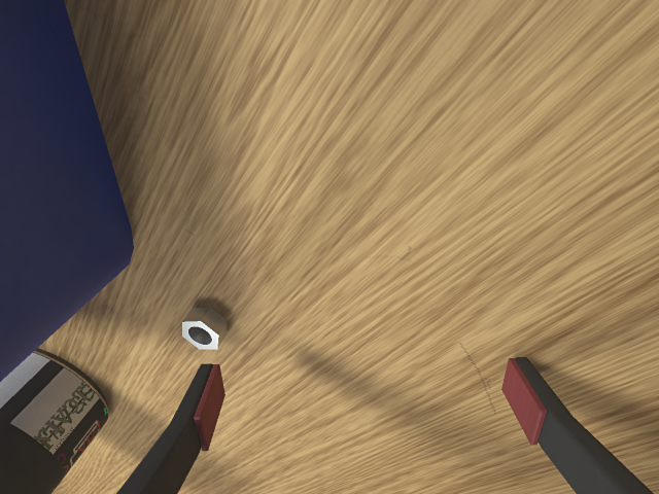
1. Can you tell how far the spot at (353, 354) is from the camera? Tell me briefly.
The spot at (353, 354) sits 6.2 inches from the camera.
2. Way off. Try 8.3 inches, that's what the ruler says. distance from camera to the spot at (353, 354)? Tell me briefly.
The depth of the spot at (353, 354) is 8.3 inches.
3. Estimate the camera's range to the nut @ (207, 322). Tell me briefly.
The nut @ (207, 322) sits 8.3 inches from the camera.
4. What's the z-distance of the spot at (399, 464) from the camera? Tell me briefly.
The camera is separated from the spot at (399, 464) by 10.3 inches.
